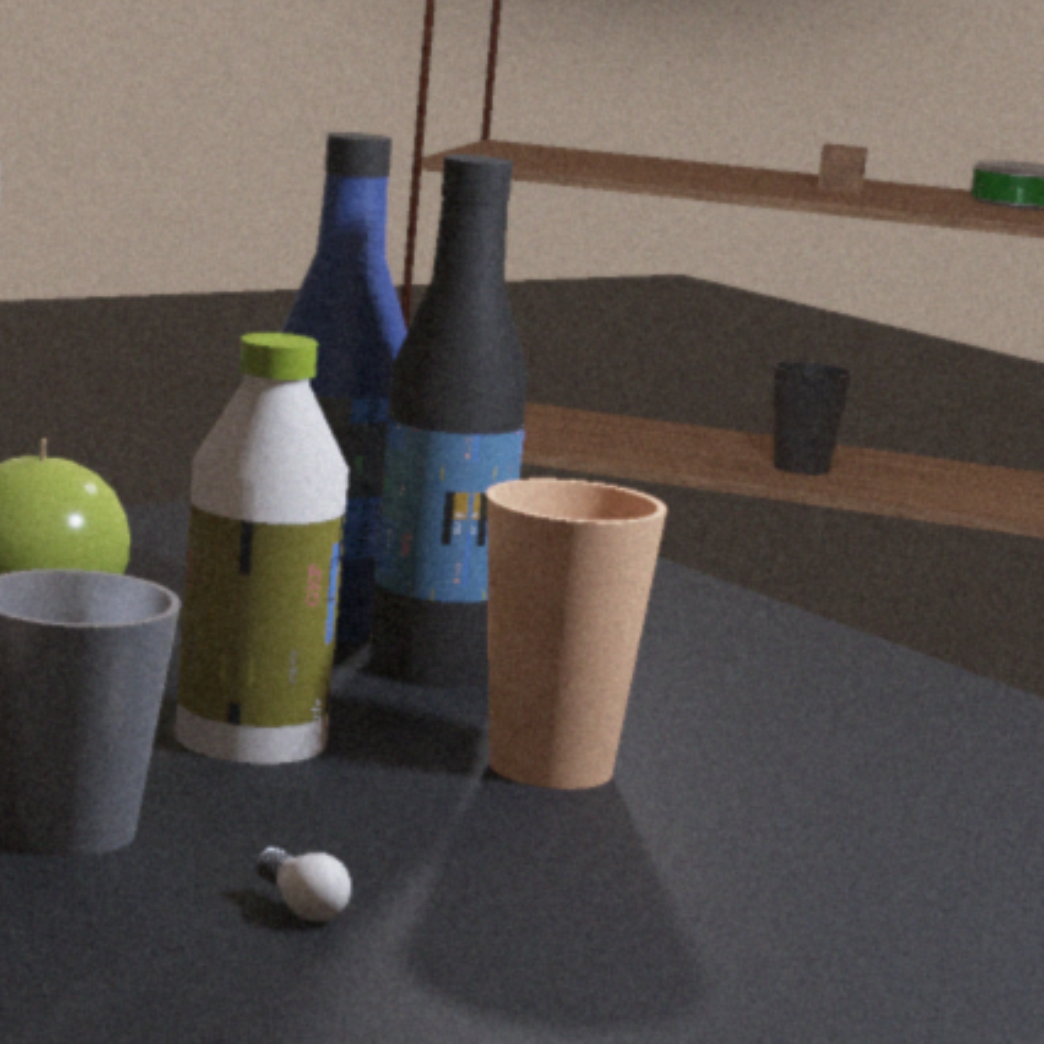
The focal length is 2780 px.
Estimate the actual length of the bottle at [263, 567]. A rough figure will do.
approx. 17 cm

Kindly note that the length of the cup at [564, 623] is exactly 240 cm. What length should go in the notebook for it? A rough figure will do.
Roughly 13 cm. The 240 cm figure must have the wrong number or unit.

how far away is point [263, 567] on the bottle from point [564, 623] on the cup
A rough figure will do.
approx. 12 cm

